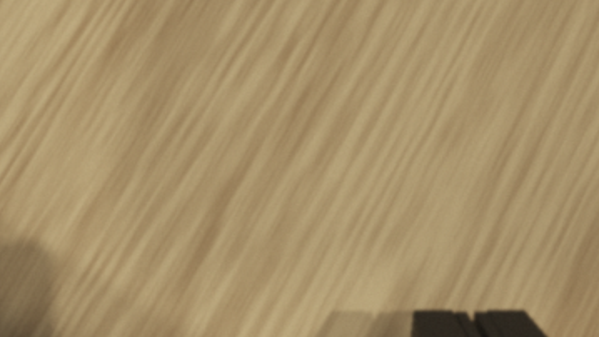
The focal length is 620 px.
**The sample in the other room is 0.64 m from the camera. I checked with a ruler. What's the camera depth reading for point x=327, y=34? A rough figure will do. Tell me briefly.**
0.14 m, roughly.

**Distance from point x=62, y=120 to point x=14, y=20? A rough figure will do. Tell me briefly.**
About 0.03 m.

